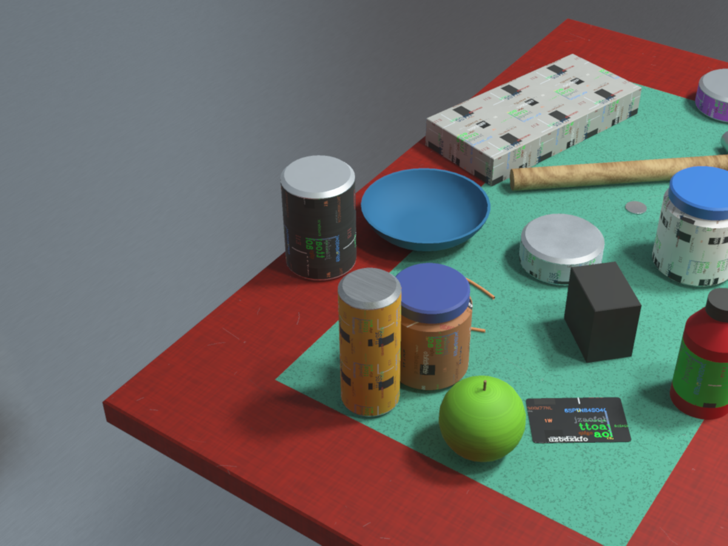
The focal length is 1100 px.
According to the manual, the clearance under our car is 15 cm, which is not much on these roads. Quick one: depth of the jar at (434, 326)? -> 95.5 cm
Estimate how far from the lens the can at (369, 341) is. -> 91.9 cm
